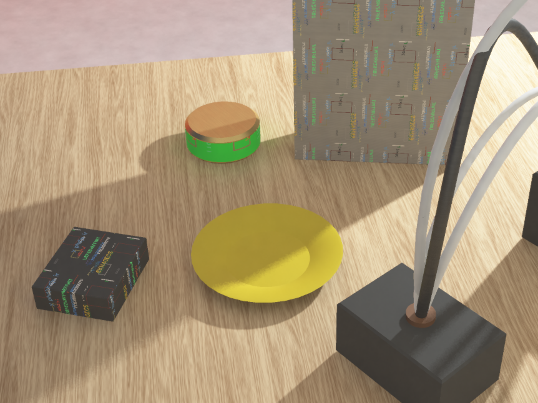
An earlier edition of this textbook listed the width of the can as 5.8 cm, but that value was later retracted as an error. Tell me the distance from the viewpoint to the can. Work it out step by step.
True span: about 8.3 cm
Edges: (185, 132), (259, 132)
Span in the image = 259 - 185 = 74 px
Focal length: about 920 px
Depth = focal length * true span / span in the image = 920 * 8.3 / 74 = 103.2 cm
